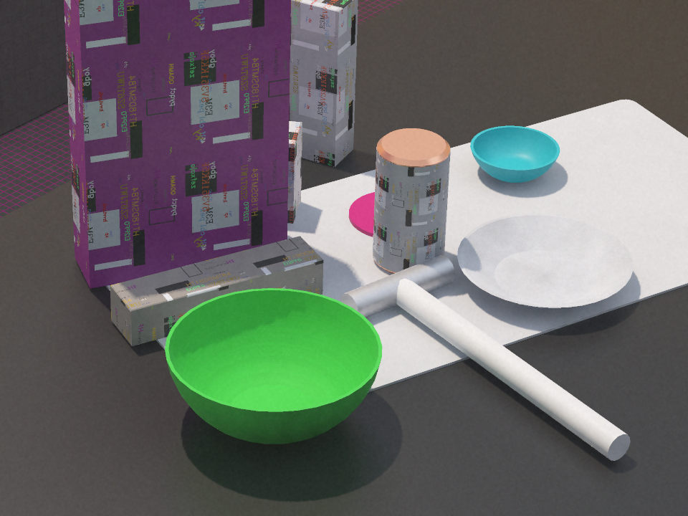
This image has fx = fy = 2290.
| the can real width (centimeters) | 6 |
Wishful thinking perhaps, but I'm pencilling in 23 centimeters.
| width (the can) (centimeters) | 6 |
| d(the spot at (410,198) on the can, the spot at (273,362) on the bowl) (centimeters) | 21 |
